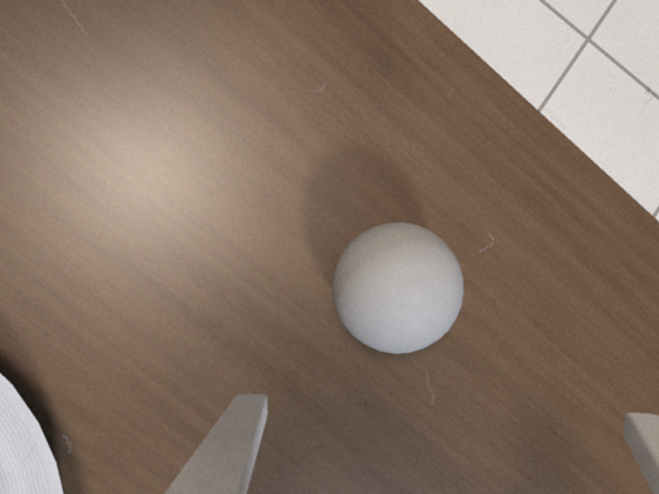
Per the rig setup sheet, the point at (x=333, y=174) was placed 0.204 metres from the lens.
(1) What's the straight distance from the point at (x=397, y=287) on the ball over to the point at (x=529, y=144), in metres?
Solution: 0.078 metres.
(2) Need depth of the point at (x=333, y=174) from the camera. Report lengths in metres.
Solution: 0.204 metres.
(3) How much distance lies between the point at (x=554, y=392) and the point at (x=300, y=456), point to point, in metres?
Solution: 0.083 metres.
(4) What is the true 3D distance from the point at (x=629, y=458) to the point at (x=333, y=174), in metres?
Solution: 0.133 metres.
